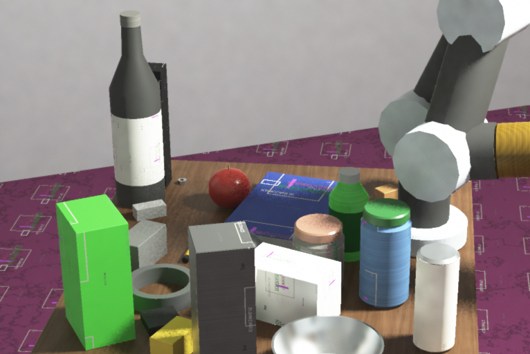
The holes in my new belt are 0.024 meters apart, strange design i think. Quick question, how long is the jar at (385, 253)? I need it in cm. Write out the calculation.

Depth: about 173.9 cm
Endpoints: (384, 308), (386, 198)
Span in the image = sqrt((386 - 384)^2 + (308 - 198)^2) = 110 px
Focal length: about 1310 px
Real span = depth * span in the image / focal length = 173.9 * 110 / 1310 = 14.6 cm
